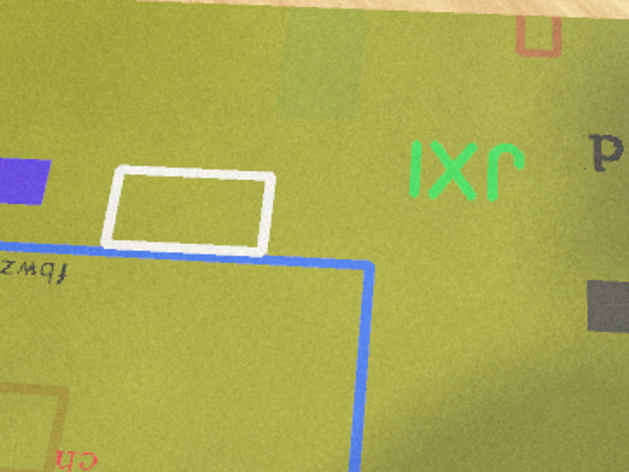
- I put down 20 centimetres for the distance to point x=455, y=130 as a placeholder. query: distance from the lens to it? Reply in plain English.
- The distance between the lens and point x=455, y=130 is 15.7 centimetres.
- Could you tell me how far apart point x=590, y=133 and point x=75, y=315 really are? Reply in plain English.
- Measured point to point, point x=590, y=133 and point x=75, y=315 are 8.2 centimetres apart.
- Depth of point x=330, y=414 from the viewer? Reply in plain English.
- The depth of point x=330, y=414 is 13.7 centimetres.
